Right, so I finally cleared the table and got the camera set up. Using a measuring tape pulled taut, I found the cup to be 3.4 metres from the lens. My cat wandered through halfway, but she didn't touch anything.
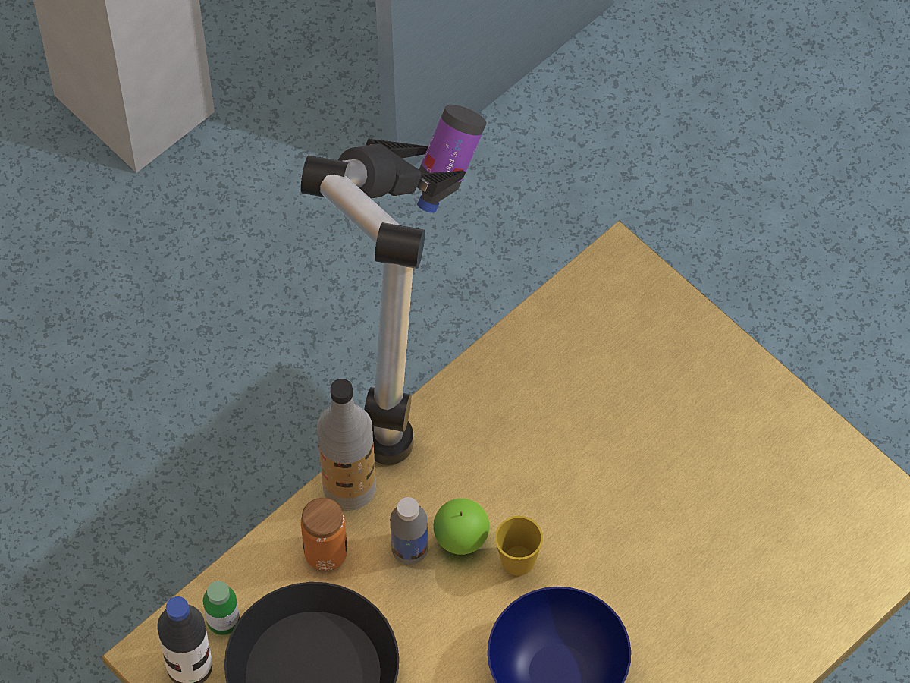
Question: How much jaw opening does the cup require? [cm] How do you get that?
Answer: Depth ≈ 340.0 cm (as stated)
Endpoints: (497, 546), (541, 546)
Apparent size = 541 - 497 = 44 px
Focal length ≈ 3130 px
Real size = depth * apparent size / focal length = 340.0 * 44 / 3130 = 4.8 cm
